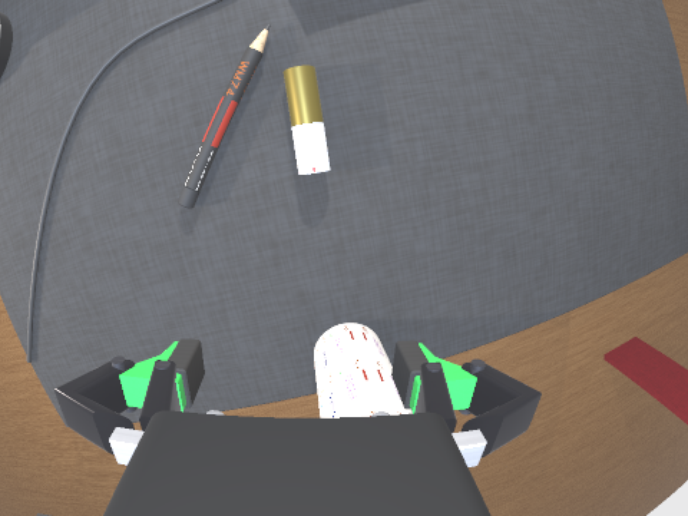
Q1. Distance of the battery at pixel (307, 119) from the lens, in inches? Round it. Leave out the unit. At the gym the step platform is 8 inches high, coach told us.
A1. 8

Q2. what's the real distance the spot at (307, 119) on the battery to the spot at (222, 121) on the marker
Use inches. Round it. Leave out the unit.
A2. 2

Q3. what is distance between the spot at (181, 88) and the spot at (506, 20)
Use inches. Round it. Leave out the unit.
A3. 10

